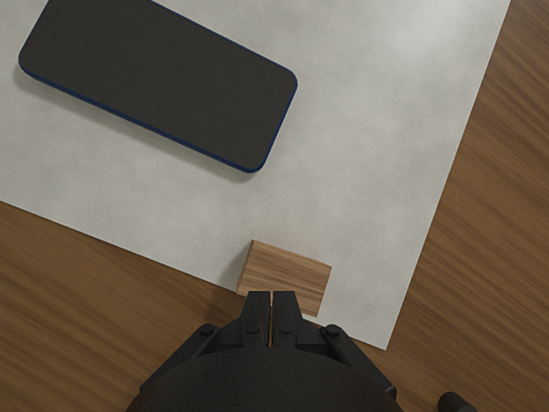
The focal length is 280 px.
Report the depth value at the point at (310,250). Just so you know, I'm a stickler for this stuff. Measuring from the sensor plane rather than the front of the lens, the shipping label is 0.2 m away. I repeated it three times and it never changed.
~0.184 m

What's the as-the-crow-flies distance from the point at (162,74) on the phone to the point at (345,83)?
~0.118 m

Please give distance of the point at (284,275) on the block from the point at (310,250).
~0.032 m

